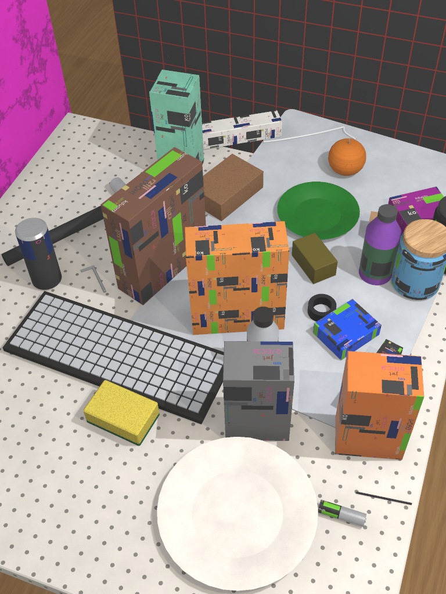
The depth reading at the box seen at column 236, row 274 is 114.2 cm.
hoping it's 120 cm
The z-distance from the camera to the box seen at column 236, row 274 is 114.2 cm.
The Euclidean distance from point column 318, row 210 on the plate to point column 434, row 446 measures 72.6 cm.
